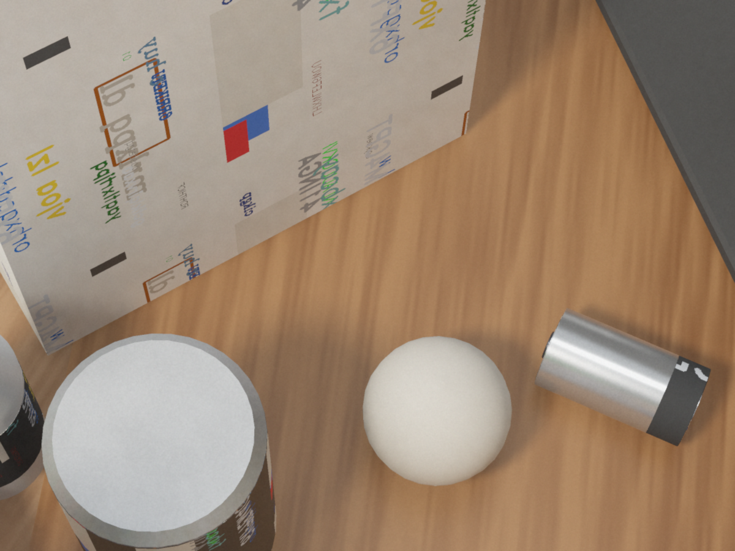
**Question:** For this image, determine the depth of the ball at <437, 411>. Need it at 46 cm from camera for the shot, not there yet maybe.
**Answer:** 62 cm

